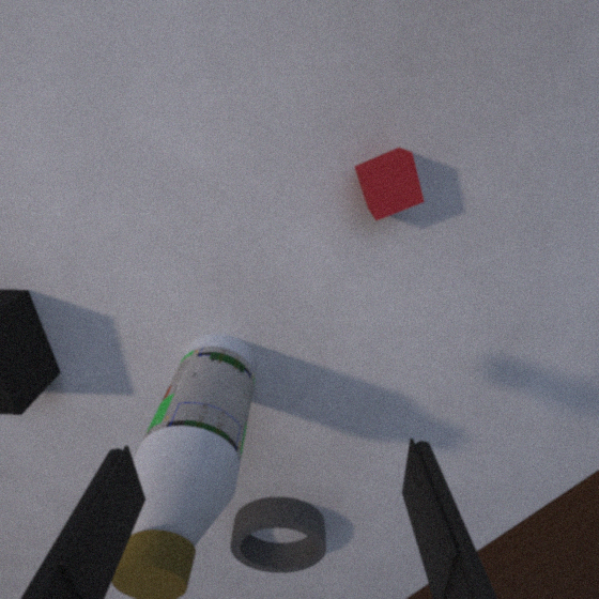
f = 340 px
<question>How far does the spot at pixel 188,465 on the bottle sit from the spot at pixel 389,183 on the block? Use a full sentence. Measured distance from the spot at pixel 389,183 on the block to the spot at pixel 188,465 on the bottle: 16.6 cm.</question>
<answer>A straight line from the spot at pixel 389,183 on the block to the spot at pixel 188,465 on the bottle would be 16.6 cm long.</answer>
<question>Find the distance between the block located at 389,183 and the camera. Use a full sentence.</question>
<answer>Along the camera's viewing axis, the block located at 389,183 is 17 cm out.</answer>
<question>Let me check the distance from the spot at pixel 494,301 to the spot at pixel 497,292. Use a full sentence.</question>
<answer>The spot at pixel 494,301 and the spot at pixel 497,292 are 0.7 cm apart.</answer>
